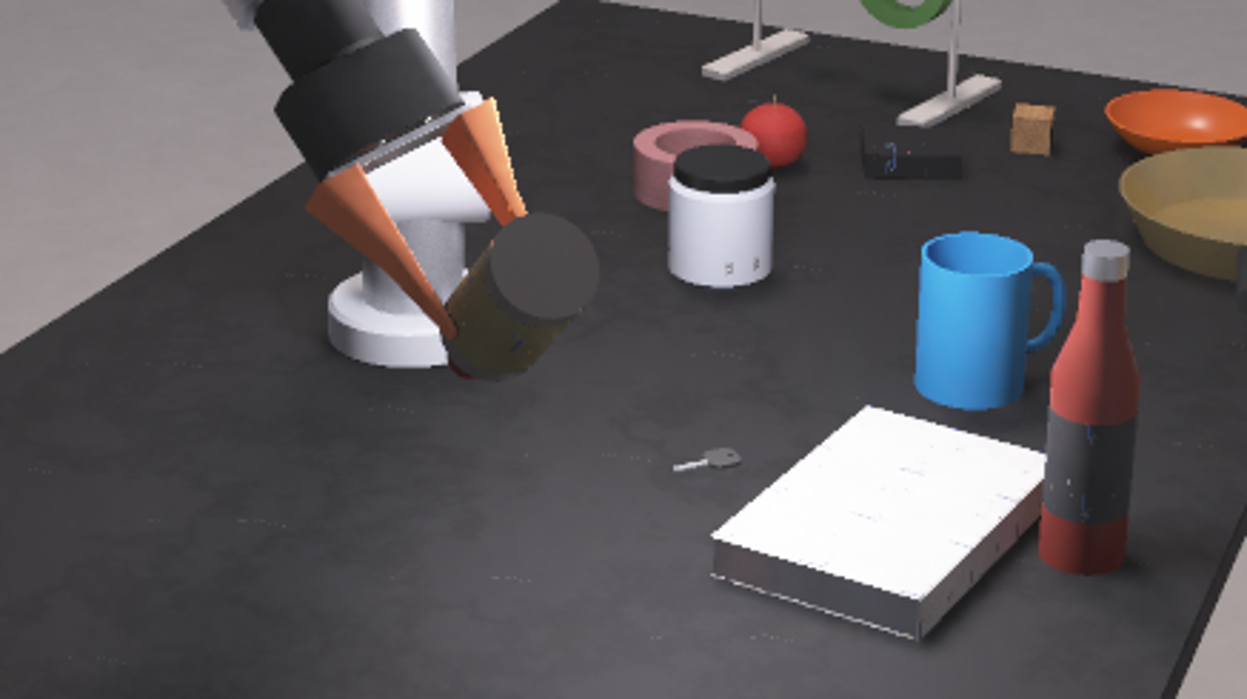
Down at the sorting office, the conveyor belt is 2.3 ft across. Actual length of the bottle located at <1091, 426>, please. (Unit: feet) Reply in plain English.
Approximately 0.8 ft.
